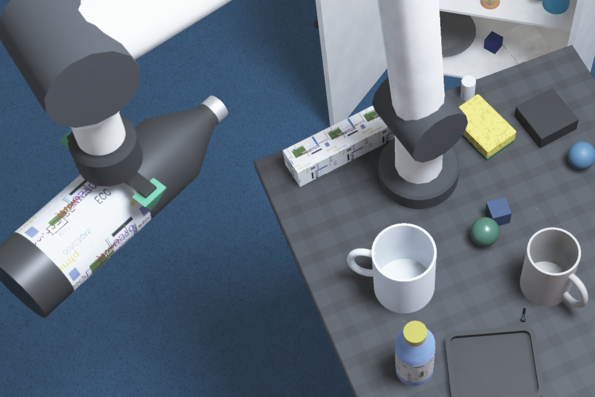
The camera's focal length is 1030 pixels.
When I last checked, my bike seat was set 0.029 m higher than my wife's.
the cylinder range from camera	1.6 m
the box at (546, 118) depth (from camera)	1.59 m
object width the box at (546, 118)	0.08 m
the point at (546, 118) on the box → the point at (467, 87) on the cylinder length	0.13 m
